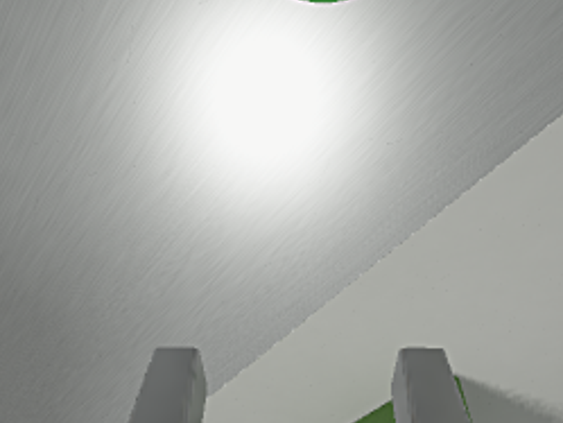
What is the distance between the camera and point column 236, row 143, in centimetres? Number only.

38

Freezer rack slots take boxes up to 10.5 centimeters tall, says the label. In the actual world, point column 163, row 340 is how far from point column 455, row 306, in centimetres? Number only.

117.4

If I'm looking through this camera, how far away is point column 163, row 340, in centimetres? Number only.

52.6

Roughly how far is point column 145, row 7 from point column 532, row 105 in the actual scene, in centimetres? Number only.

26.1

